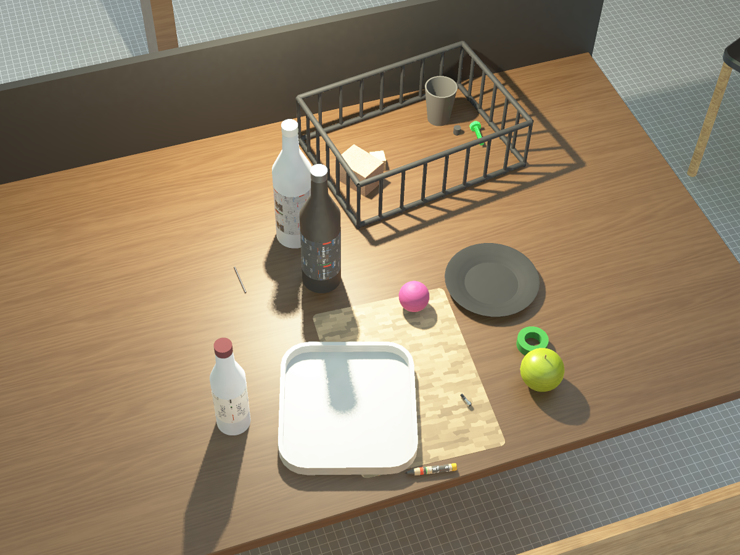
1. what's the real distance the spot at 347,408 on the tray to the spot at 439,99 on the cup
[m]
0.76
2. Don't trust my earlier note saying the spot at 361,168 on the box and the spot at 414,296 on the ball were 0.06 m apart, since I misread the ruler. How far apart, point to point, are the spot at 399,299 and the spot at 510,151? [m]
0.5
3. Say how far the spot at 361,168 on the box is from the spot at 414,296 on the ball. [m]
0.35
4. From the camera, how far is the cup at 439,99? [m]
2.44
